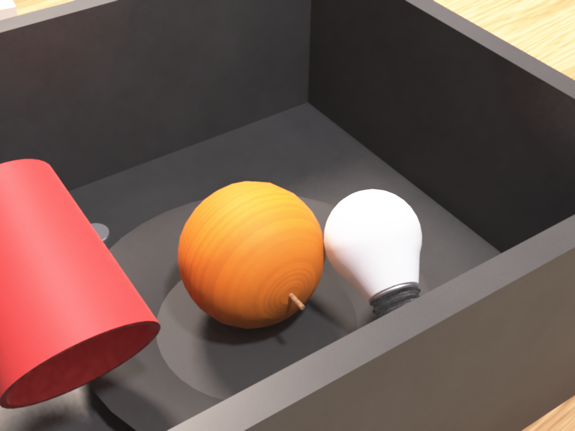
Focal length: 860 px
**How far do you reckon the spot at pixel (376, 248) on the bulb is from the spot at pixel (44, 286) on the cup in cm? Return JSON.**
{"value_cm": 15.3}

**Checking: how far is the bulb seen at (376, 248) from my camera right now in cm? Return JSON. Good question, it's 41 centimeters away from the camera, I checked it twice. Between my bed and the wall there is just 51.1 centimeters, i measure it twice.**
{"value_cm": 41}

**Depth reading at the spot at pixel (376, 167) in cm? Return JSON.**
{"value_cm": 56.7}

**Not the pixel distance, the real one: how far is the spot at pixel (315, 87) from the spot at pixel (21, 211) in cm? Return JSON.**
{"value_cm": 29}

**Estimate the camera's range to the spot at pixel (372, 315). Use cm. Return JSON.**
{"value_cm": 45.6}

